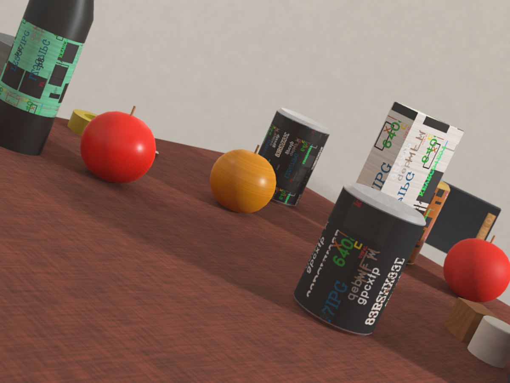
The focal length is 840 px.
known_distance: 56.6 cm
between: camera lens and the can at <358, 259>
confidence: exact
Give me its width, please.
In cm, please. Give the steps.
Distance = 56.6 cm (from the question)
Edge pixels: (317, 240), (398, 280)
Size in the image = √((398 − 317)² + (280 − 240)²) = 90 px
Actual size = distance × size in the image ÷ focal length = 56.6 × 90 ÷ 840 = 6.1 cm
